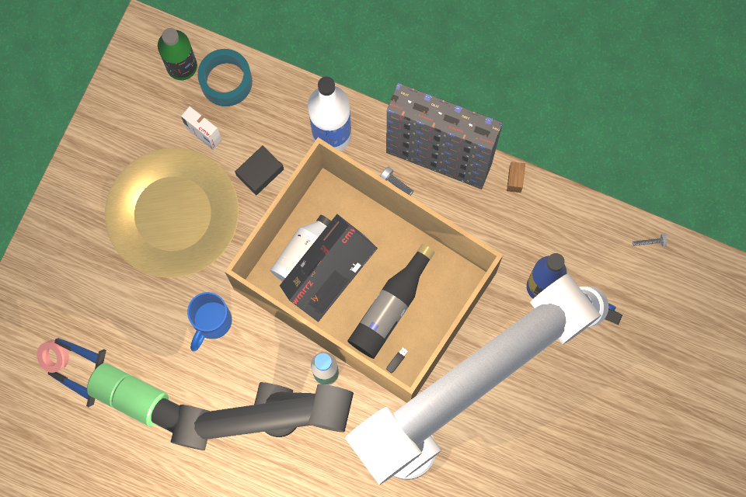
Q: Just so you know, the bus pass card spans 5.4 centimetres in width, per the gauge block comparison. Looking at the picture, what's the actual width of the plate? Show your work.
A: Depth ≈ 284.9 cm
Edges: (105, 212), (238, 212)
Span in the image = 238 - 105 = 133 px
Focal length ≈ 1490 px
Physical span = depth × span in the image / focal length = 284.9 × 133 / 1490 = 25.4 cm
